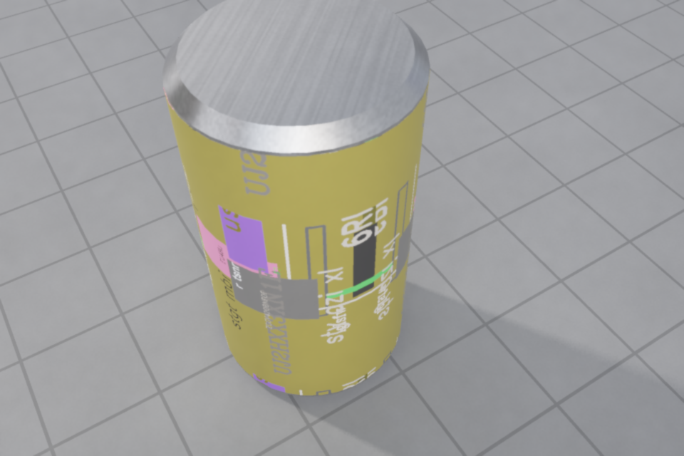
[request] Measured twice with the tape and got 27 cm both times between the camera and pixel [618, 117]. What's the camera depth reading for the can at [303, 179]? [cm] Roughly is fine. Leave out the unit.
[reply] 12
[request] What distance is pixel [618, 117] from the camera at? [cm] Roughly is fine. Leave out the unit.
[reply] 27
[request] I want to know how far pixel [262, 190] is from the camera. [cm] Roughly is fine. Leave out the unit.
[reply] 13
